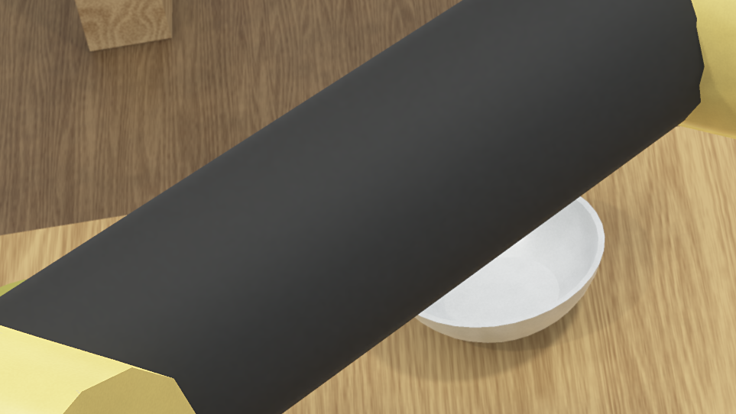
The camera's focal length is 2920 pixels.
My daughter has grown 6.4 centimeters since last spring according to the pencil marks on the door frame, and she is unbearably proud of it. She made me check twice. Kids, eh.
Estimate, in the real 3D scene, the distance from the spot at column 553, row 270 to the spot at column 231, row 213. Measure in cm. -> They're about 59.2 centimeters apart.
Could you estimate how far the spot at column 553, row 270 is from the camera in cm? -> It's roughly 142.8 centimeters from the lens.
